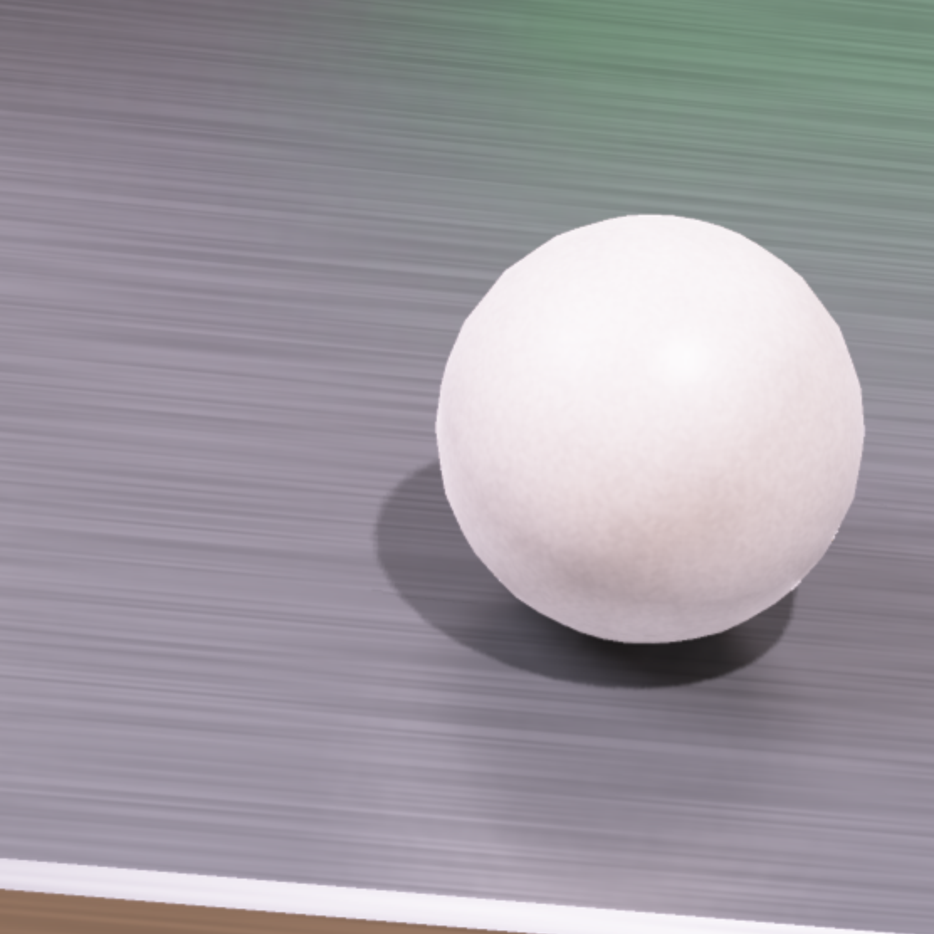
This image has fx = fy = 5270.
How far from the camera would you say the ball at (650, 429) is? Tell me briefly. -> That's 0.507 m.
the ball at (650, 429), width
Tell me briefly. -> Probably around 0.042 m.
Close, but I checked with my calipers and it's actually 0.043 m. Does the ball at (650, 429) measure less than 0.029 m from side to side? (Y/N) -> N
